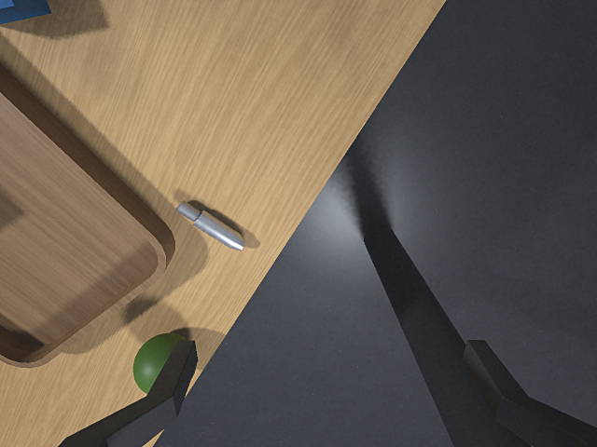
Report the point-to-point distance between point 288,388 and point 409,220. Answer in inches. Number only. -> 29.4
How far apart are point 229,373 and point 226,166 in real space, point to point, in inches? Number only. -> 46.3
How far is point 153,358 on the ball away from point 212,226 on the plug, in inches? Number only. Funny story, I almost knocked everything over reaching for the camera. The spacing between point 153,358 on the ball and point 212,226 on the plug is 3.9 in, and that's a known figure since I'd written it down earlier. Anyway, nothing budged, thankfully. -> 3.9
